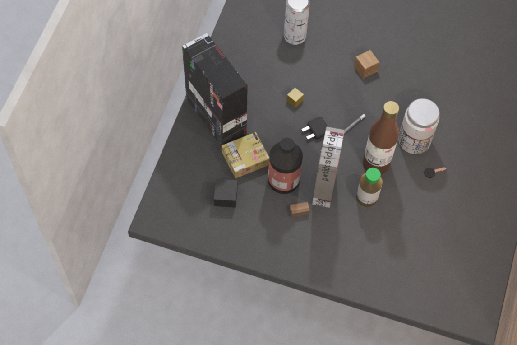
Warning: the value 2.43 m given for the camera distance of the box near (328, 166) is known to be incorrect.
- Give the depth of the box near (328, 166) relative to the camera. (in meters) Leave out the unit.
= 1.92
